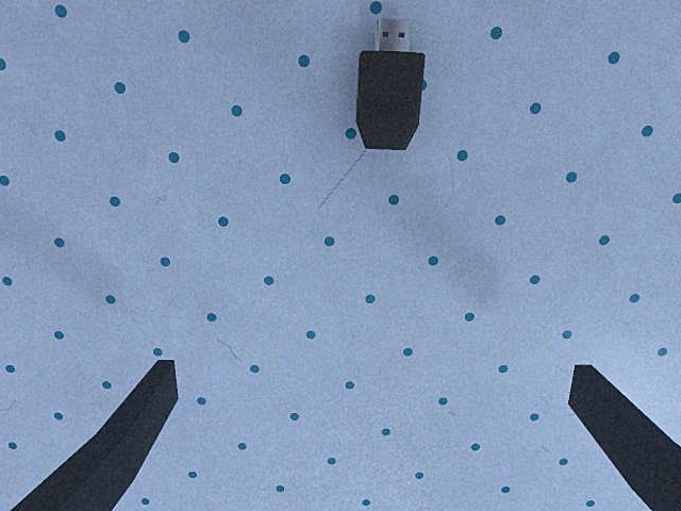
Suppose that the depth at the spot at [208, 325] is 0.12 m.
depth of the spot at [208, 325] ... 0.12 m
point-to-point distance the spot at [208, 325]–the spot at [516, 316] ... 0.077 m
